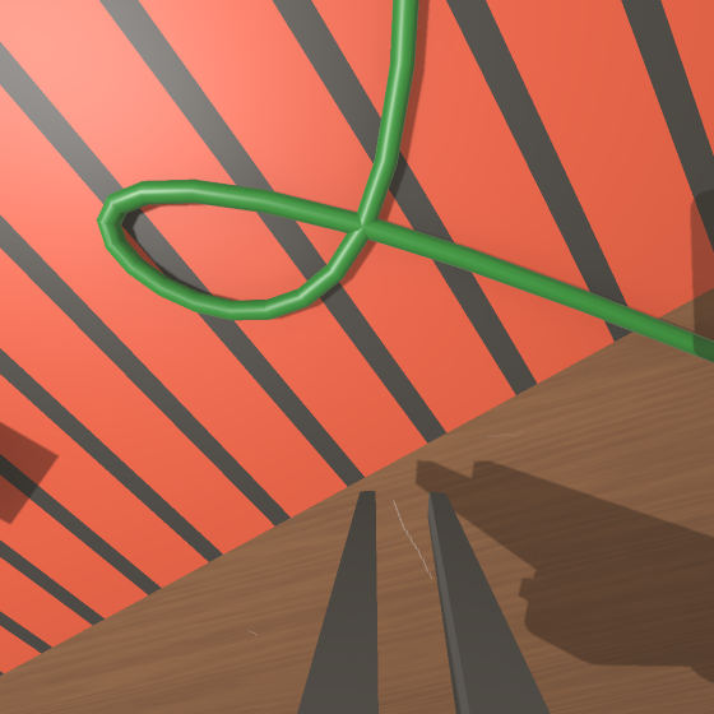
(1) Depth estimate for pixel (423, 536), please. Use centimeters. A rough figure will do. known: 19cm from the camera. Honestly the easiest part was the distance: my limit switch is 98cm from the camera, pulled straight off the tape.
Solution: The range from the camera to pixel (423, 536) is 19cm.
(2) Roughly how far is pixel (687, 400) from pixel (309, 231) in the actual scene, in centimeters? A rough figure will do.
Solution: Between pixel (687, 400) and pixel (309, 231), the distance is 15cm.
